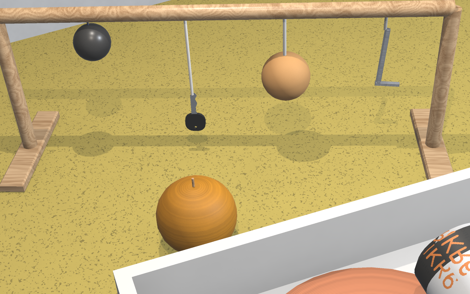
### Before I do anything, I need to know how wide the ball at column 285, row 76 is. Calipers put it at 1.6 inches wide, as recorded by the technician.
1.6 inches

